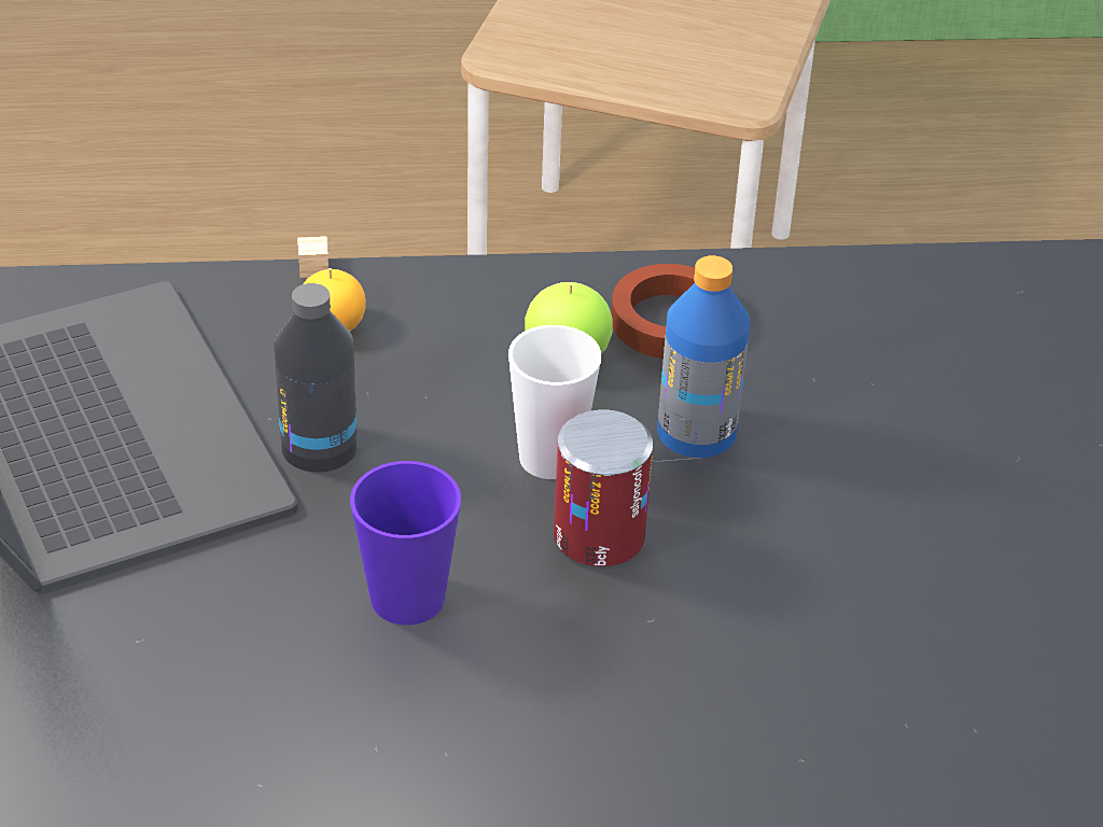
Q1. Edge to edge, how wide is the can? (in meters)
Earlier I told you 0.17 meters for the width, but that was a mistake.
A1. 0.07

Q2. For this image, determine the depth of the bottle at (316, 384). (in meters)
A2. 1.69

